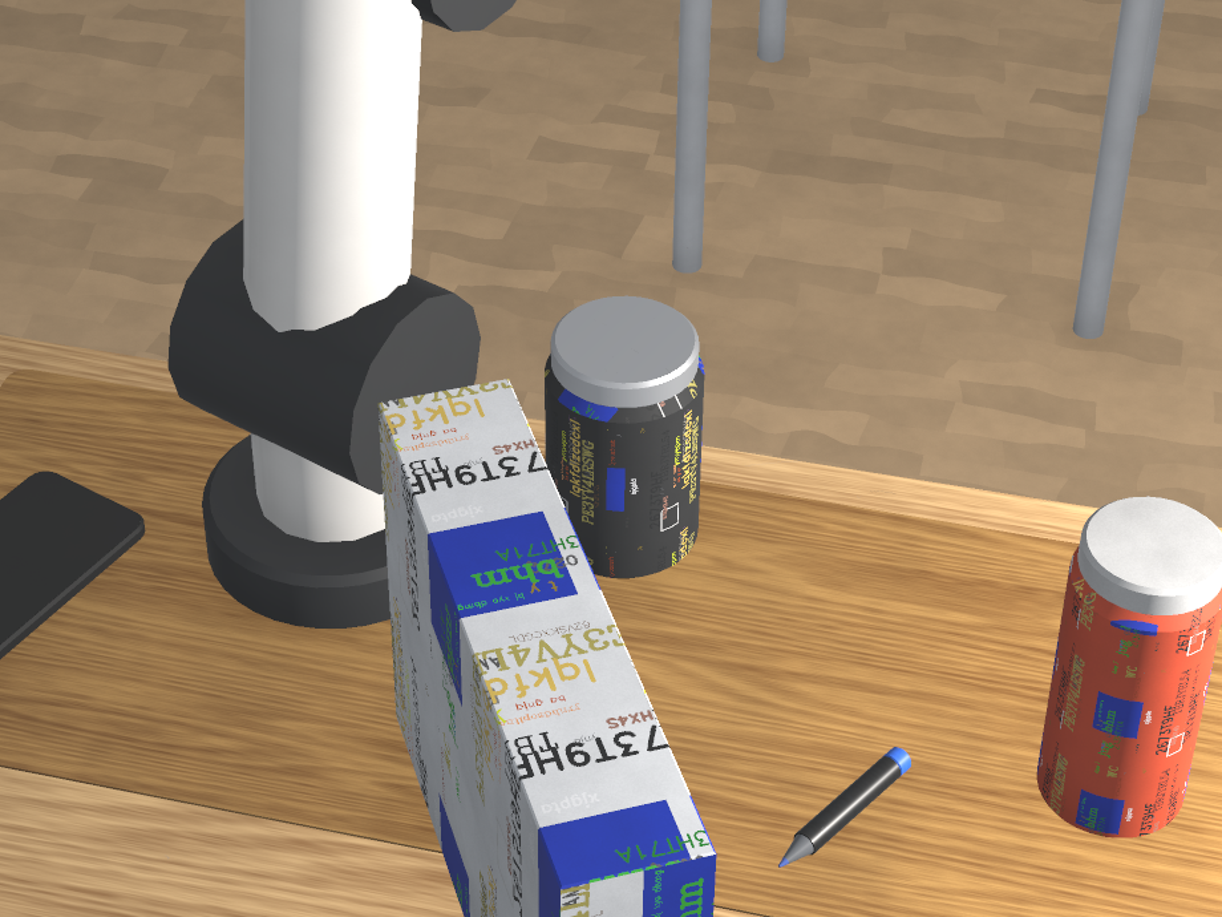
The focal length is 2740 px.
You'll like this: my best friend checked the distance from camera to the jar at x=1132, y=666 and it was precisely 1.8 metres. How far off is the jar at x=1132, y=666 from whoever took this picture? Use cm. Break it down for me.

Depth = 180.0 cm (given)
No estimate is needed, so the answer is 180.0 cm.
